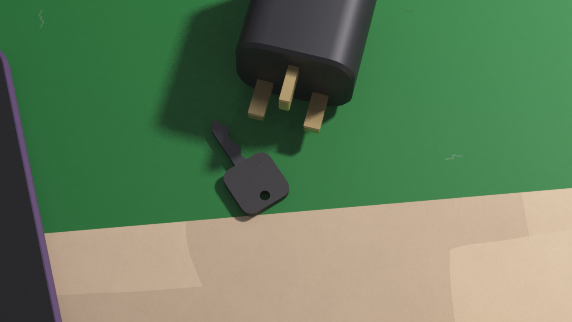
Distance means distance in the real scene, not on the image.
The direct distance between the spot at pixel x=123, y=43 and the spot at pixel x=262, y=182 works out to 83 mm.
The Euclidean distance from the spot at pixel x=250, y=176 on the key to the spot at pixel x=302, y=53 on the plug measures 53 mm.
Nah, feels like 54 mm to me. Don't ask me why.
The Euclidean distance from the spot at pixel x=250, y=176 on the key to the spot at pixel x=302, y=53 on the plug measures 53 mm.
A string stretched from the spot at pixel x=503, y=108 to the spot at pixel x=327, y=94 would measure 72 mm.
